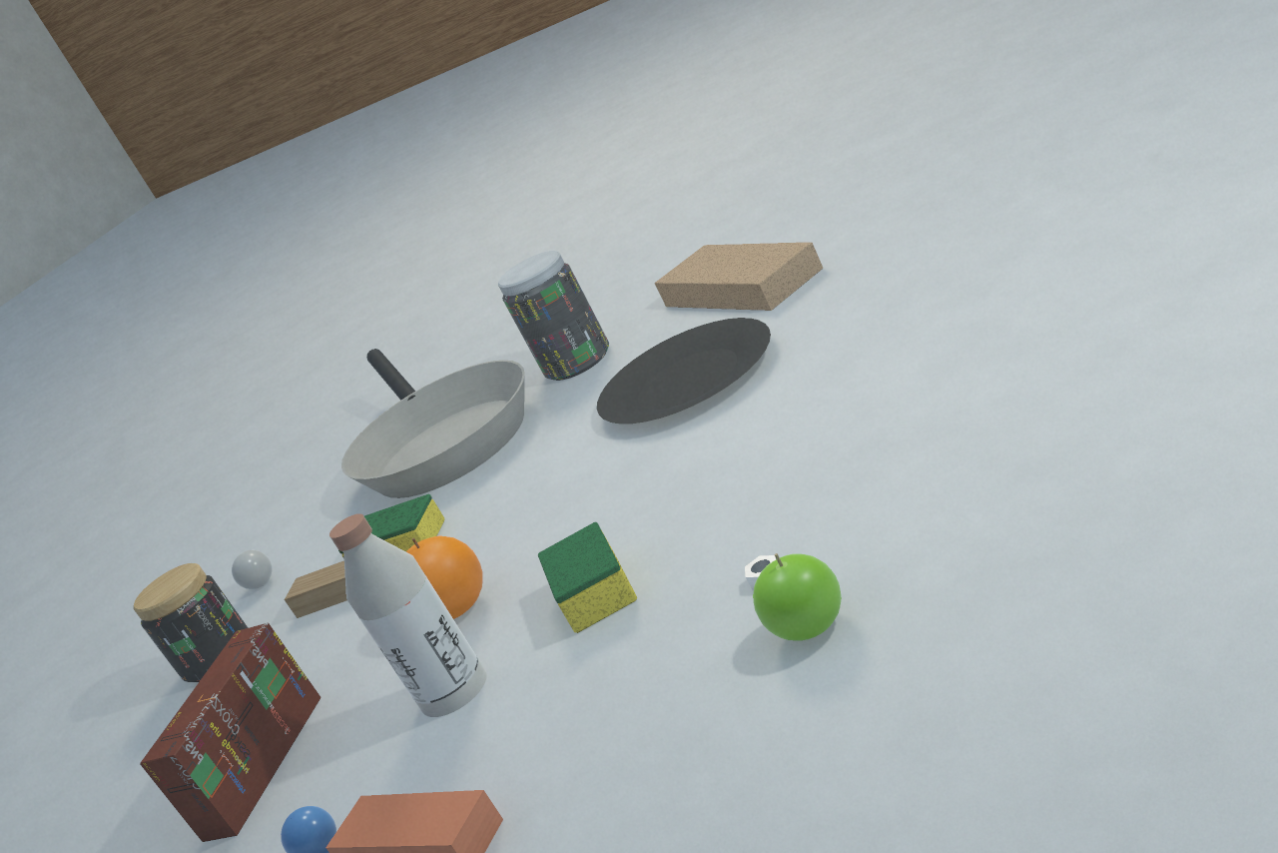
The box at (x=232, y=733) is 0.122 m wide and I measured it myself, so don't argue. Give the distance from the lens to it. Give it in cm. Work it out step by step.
True span = 12.2 cm (your figure)
Endpoints: (187, 697), (279, 764)
Span in pixels = √((279 - 187)² + (764 - 697)²) = 114 px
Focal length ≈ 1330 px
Distance = focal length × true span / span in pixels = 1330 × 12.2 / 114 = 142.3 cm
